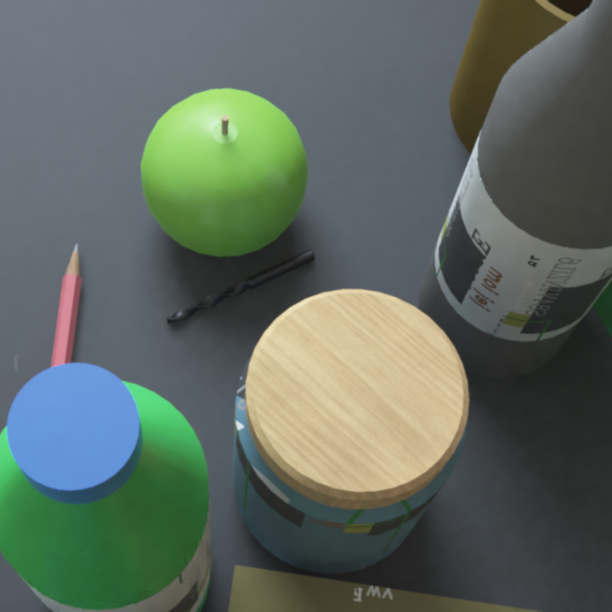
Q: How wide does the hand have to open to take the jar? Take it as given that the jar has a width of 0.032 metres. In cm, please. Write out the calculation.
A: Real size = 3.2 cm (your figure)
So the width is 3.2 cm.
